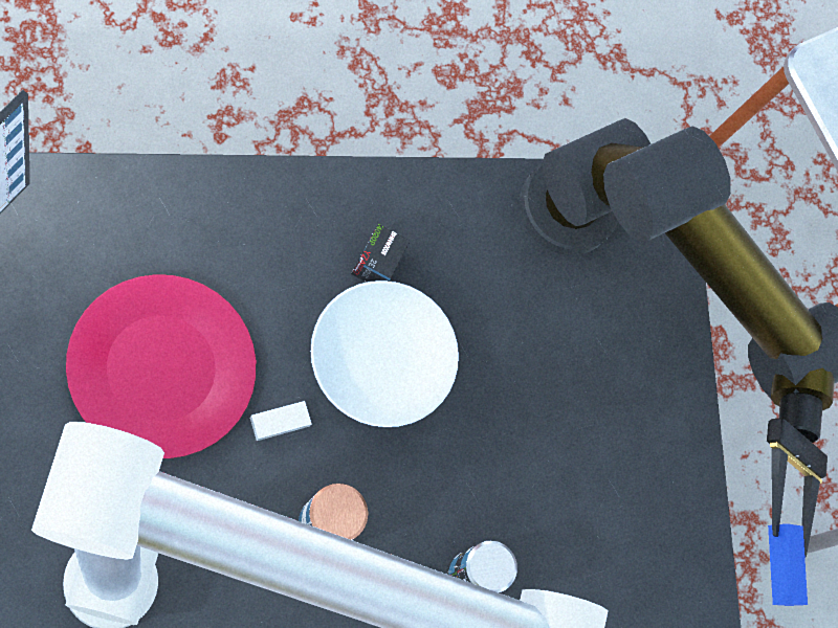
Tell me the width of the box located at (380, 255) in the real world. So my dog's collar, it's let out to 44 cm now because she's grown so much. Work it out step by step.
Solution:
Distance ≈ 232.0 cm
Endpoints: (365, 249), (396, 265)
Apparent size = sqrt((396 - 365)^2 + (265 - 249)^2) = 35 px
Focal length ≈ 1740 px
Actual size = distance * apparent size / focal length = 232.0 * 35 / 1740 = 4.7 cm
